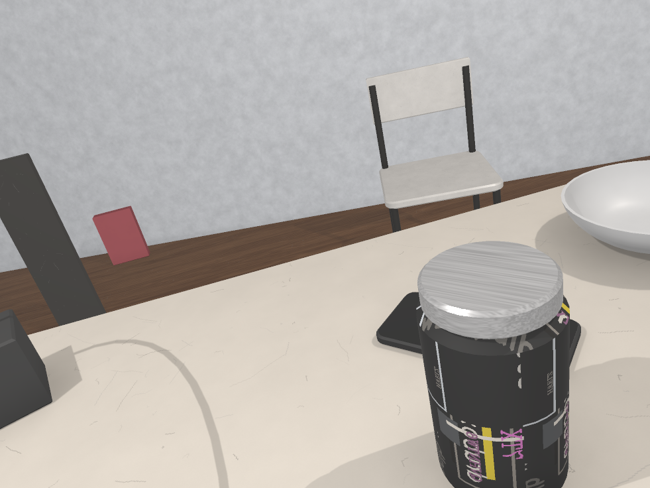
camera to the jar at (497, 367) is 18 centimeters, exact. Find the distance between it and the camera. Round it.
18 centimeters.
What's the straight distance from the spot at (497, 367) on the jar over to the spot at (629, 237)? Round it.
21 centimeters.
